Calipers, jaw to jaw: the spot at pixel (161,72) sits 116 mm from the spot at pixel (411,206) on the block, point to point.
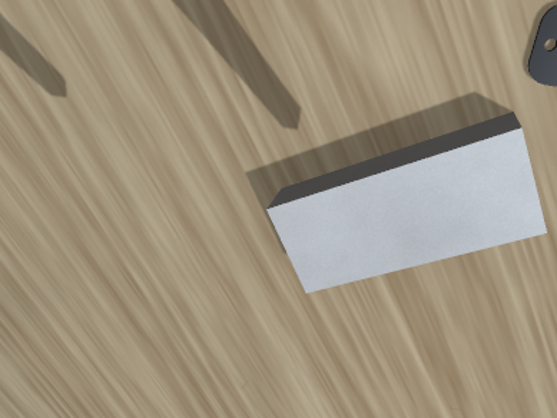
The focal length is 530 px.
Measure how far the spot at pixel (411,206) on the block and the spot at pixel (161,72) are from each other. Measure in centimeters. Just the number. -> 11.6
